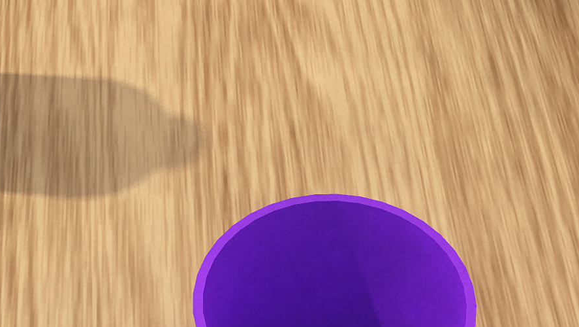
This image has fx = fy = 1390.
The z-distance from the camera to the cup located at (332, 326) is 48.6cm.
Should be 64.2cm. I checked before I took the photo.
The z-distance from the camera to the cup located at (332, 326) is 64.2cm.
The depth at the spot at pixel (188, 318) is 70.8cm.
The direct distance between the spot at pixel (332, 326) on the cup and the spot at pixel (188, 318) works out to 9.7cm.
